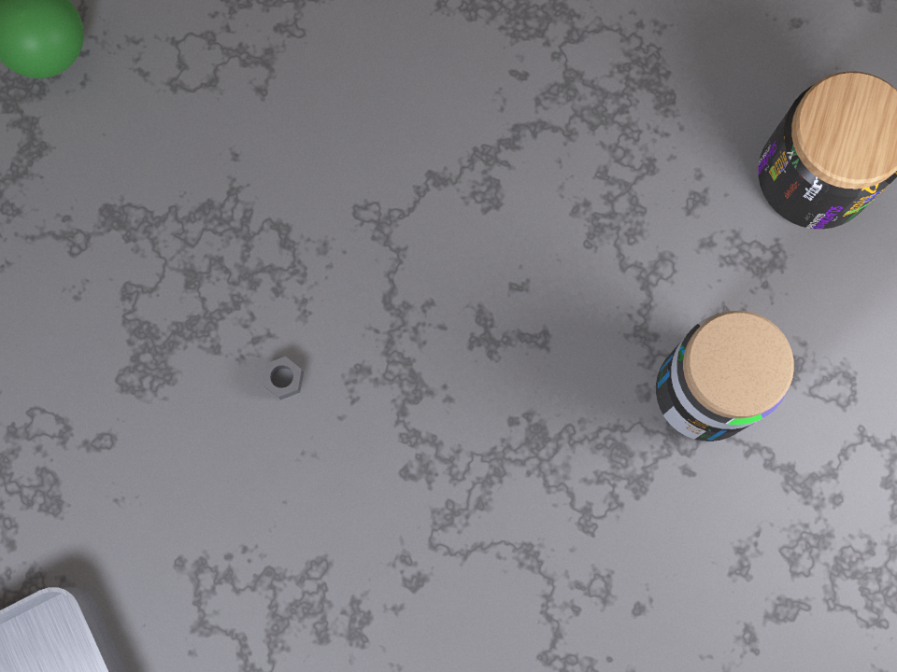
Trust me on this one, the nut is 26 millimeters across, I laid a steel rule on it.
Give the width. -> 26 millimeters
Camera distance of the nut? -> 750 millimeters
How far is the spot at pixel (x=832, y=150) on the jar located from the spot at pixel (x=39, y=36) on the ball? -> 458 millimeters
